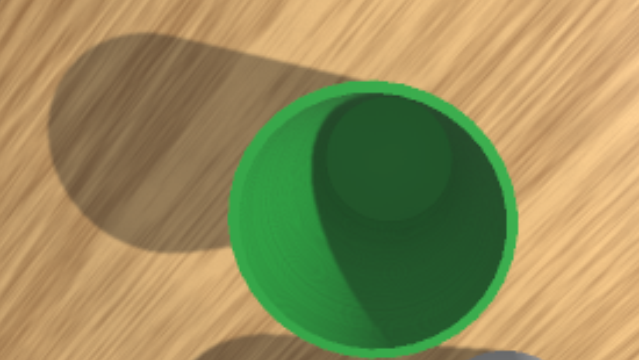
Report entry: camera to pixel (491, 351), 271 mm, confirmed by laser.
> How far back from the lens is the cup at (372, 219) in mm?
approx. 261 mm
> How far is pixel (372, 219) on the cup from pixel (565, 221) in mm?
approx. 73 mm
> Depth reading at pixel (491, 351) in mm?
271 mm
